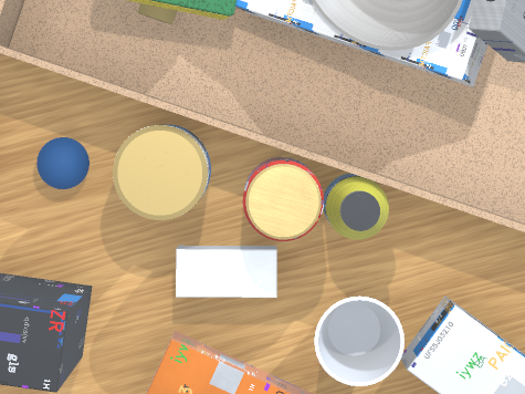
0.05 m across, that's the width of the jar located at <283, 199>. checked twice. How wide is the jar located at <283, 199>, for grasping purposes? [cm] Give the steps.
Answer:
Real size = 5.0 cm, as given
So the width is 5.0 cm.
